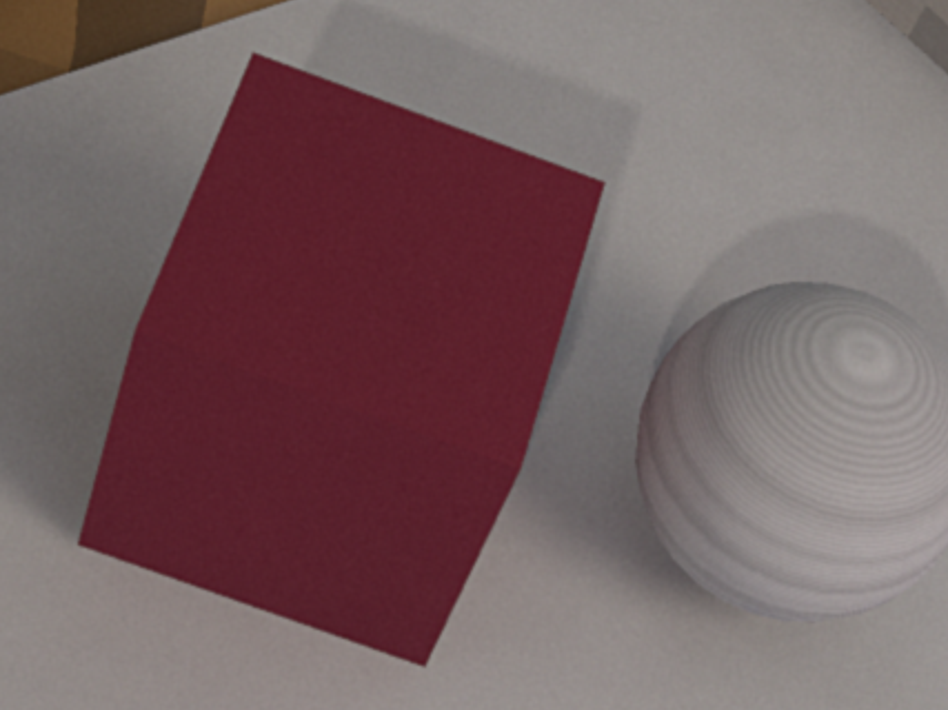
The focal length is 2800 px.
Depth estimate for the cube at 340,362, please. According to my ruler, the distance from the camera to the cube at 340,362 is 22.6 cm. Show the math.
Depth: about 22.6 cm (from the question)
So the depth is 22.6 cm.
